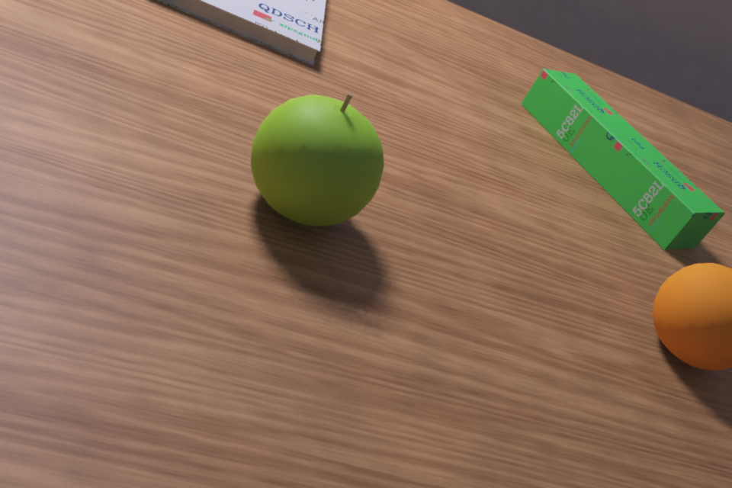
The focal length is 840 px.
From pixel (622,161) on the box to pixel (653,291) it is 126mm.
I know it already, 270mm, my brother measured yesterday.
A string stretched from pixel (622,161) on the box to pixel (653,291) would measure 270mm.
